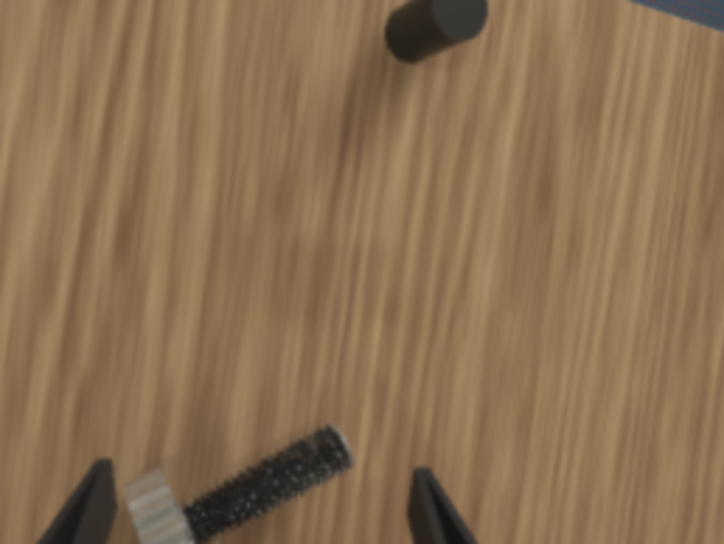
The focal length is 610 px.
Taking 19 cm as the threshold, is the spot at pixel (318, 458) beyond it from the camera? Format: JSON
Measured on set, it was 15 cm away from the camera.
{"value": false}
